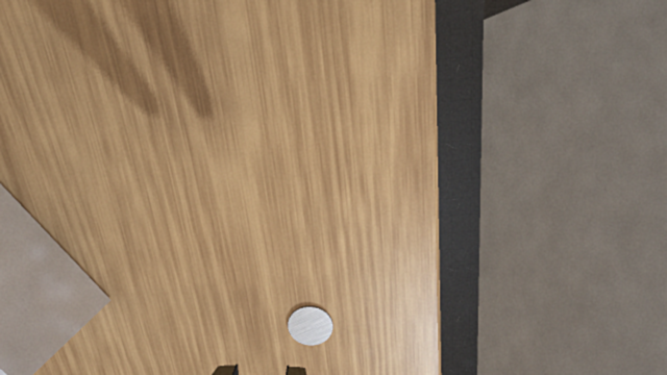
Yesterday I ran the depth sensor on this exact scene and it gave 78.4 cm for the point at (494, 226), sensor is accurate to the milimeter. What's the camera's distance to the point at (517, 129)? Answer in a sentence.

It's 64 cm away.

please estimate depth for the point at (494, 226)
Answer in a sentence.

It's 78.4 cm.

